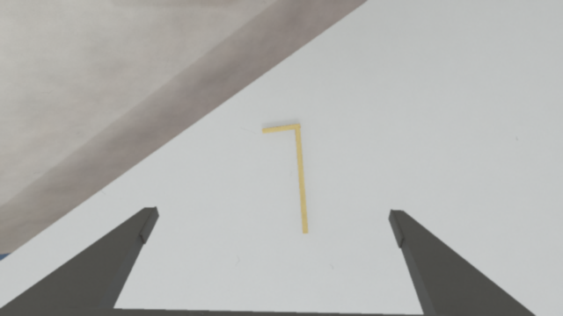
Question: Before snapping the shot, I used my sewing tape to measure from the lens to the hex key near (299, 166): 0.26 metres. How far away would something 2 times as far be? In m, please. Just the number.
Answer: 0.52

